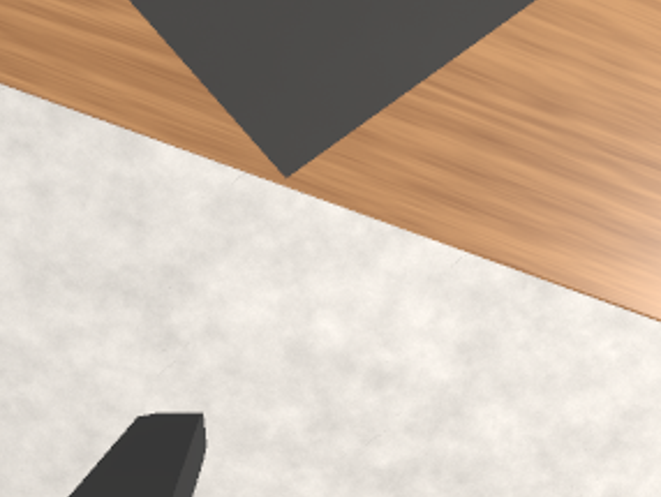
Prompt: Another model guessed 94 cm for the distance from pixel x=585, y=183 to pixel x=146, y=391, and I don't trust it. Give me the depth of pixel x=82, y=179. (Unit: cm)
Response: roughly 130.2 cm

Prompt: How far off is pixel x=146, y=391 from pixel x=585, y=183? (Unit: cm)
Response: roughly 116.7 cm

